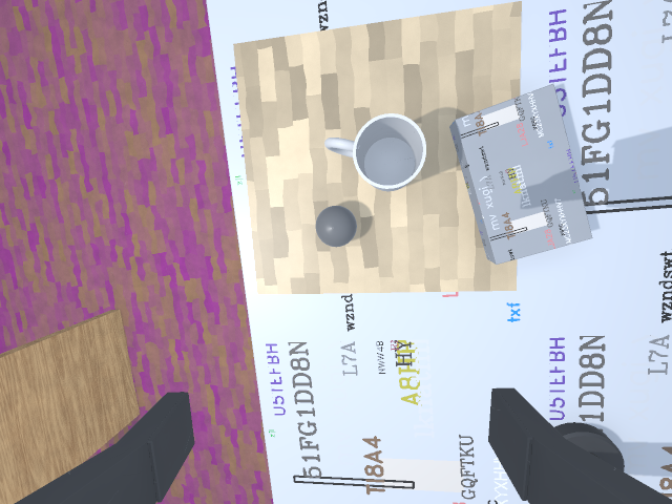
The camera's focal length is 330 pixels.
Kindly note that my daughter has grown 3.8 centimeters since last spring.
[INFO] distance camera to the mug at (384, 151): 40.1 centimeters.
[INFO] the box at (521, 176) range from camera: 35 centimeters.
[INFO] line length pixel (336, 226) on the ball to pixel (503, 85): 24.4 centimeters.
